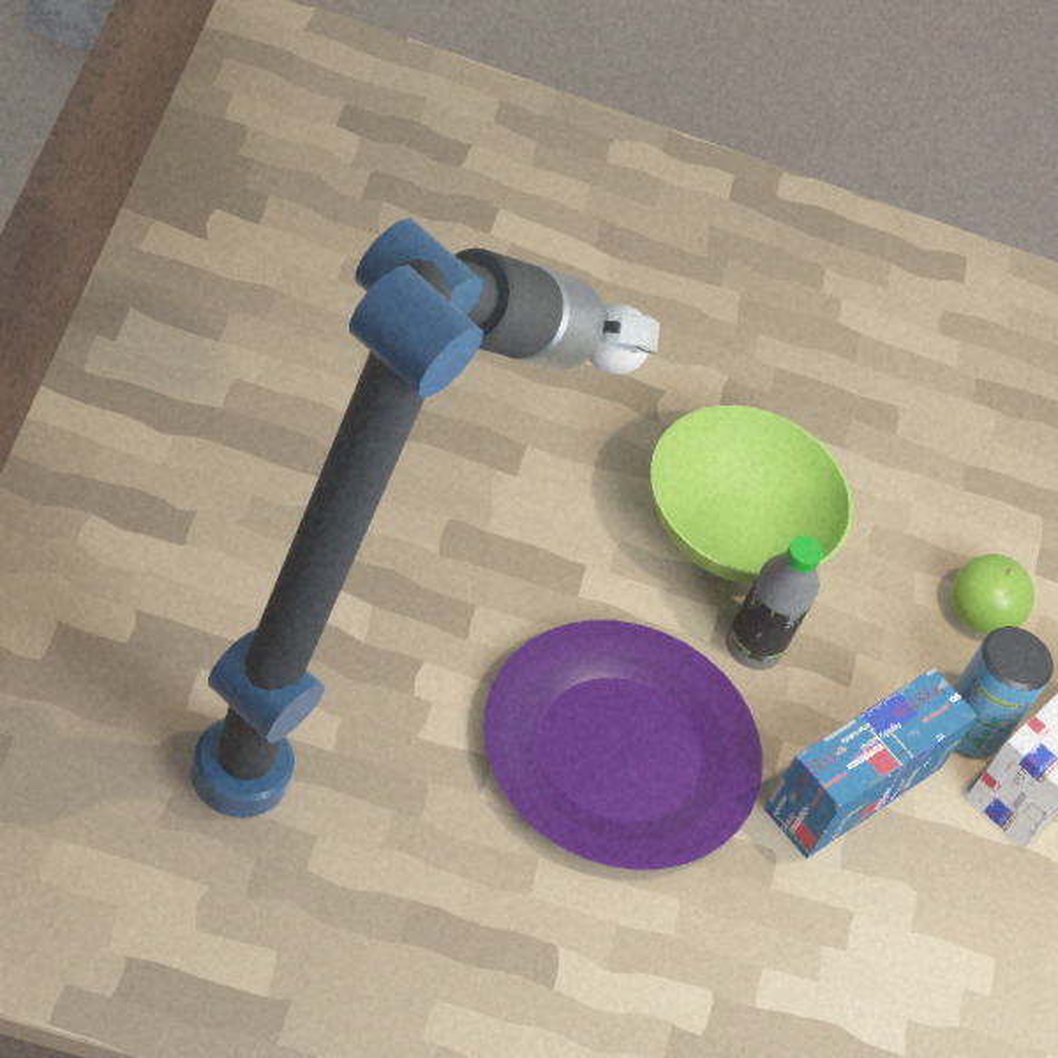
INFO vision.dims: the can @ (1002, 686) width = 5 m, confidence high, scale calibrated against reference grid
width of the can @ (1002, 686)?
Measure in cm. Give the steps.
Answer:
5 m can't be right, so I'll go by the picture.
Distance ≈ 228.8 cm
Opposite edges: (963, 670), (1025, 713)
Apparent size = √((1025 − 963)² + (713 − 670)²) = 75 px
Focal length ≈ 2640 px
Actual size = distance × apparent size ÷ focal length = 228.8 × 75 ÷ 2640 = 6.5 cm
